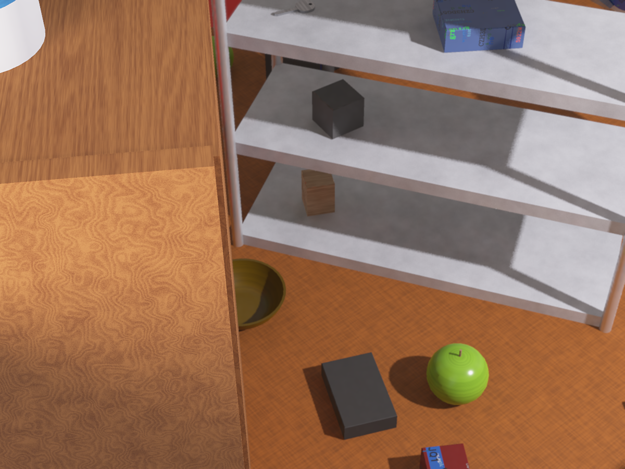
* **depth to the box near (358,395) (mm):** 1157
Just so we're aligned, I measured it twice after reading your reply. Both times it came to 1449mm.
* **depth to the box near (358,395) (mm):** 1449
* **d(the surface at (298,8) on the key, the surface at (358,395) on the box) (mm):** 535
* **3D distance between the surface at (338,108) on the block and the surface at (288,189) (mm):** 274
